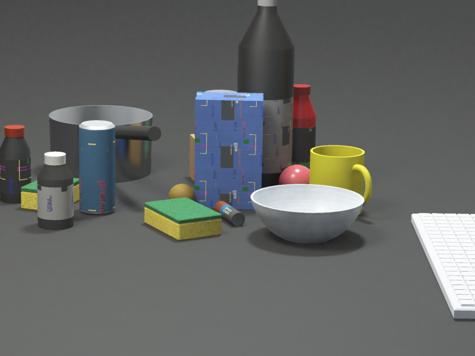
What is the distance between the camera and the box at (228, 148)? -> 7.3 ft.
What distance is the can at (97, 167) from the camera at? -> 7.2 ft.
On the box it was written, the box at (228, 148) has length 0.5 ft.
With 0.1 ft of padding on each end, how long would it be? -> 0.7 ft.
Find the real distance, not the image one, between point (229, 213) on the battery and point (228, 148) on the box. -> 0.4 ft.
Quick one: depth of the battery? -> 6.5 ft.
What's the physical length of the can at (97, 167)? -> 0.4 ft.
